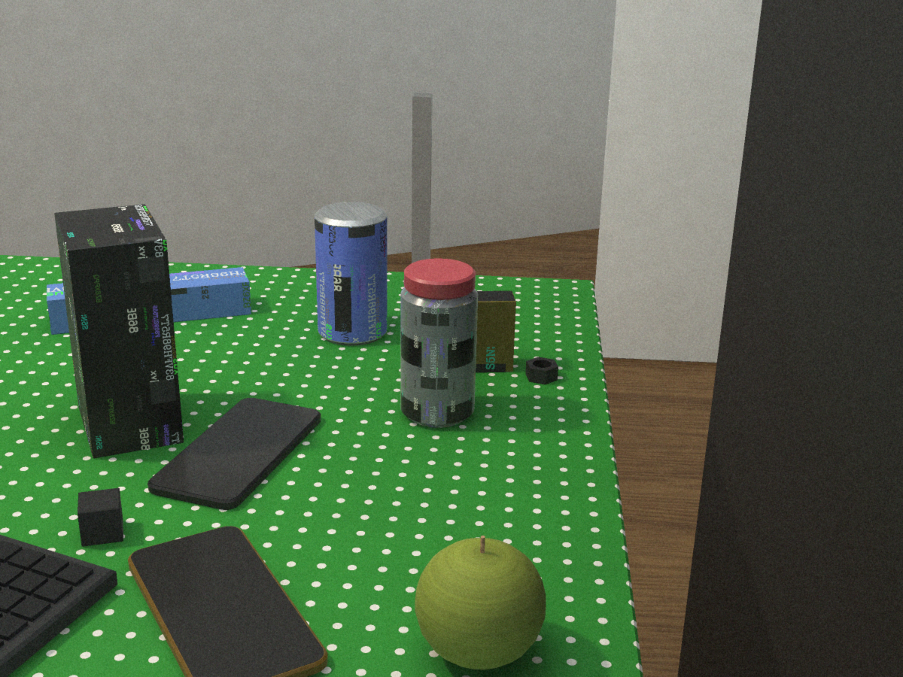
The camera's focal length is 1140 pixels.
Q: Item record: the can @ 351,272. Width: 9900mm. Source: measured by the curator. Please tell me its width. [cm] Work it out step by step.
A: 9900mm can't be right, so I'll go by the picture.
Depth ≈ 105.1 cm
Opposite edges: (316, 274), (386, 273)
Apparent size = √((386 - 316)² + (274 - 273)²) = 70 px
Physical size = depth · apparent size / focal length = 105.1 · 70 / 1140 = 6.5 cm
